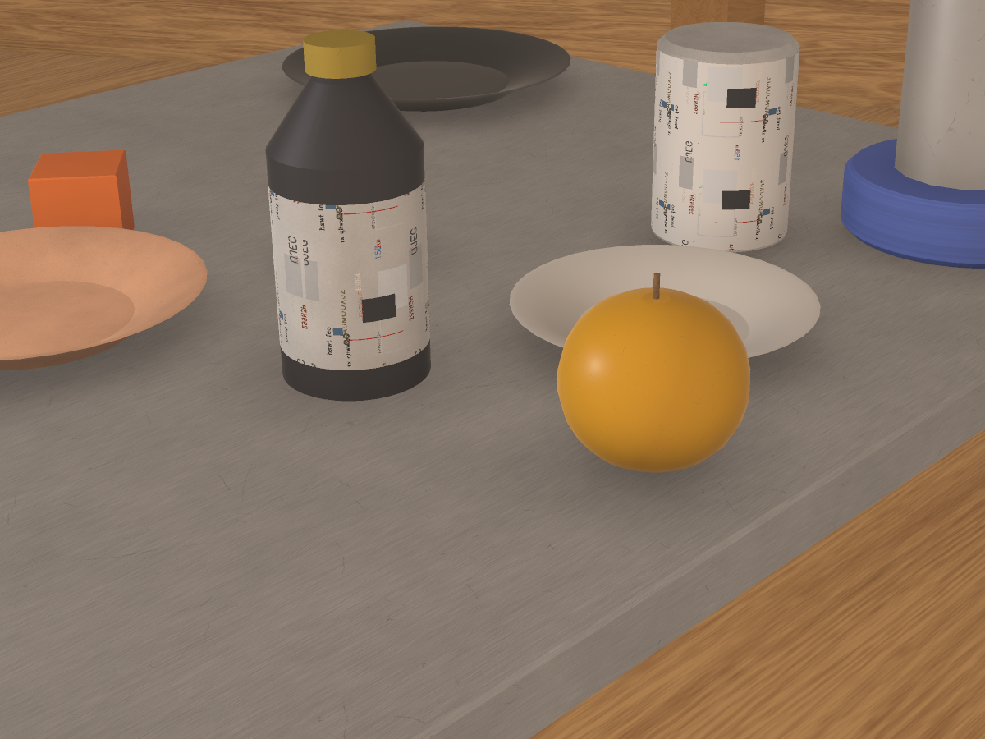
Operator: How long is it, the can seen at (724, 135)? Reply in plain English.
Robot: 4.7 inches.
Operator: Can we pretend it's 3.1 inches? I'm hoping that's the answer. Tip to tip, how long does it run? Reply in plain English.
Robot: That's around 4.7 inches.
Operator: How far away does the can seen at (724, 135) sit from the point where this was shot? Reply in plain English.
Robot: The camera is 32.4 inches from the can seen at (724, 135).
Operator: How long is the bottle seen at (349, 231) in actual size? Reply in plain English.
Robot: It's about 6.2 inches long.
